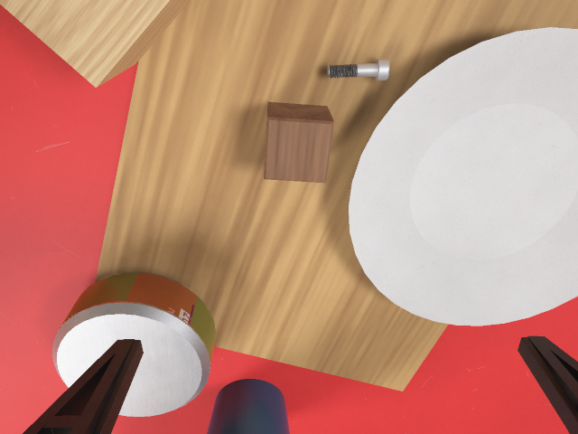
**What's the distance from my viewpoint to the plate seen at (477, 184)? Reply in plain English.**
It's about 9 inches away.

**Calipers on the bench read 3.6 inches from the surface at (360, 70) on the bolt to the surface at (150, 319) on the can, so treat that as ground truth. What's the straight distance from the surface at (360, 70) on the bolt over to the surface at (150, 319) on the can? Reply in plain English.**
3.6 inches

